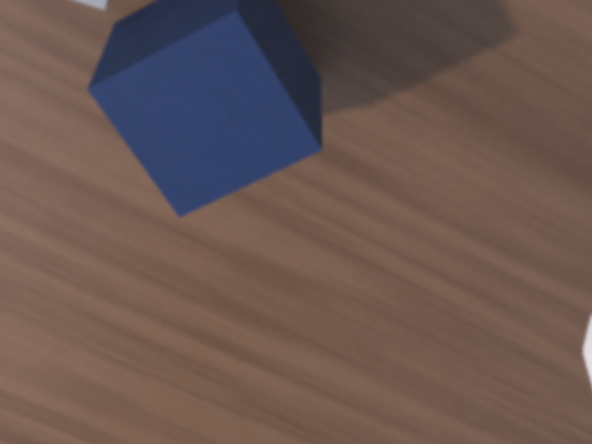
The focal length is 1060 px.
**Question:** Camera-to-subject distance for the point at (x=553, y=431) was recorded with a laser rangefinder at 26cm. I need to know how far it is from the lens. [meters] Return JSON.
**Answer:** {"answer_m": 0.26}

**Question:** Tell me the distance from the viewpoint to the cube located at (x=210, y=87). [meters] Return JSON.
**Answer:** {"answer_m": 0.178}

